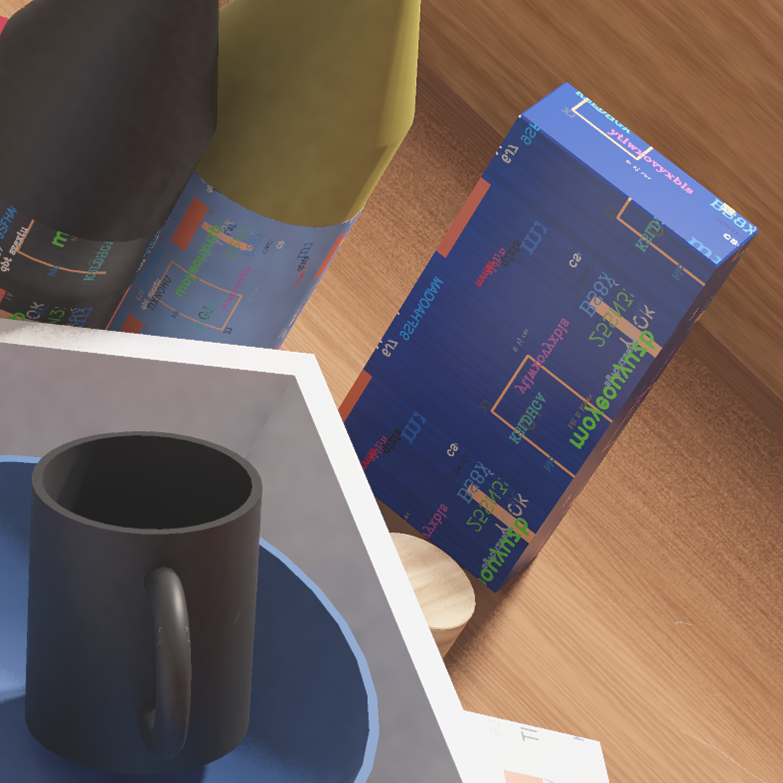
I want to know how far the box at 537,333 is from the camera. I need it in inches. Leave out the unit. 54.3
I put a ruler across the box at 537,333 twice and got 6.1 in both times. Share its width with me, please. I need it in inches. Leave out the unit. 6.1
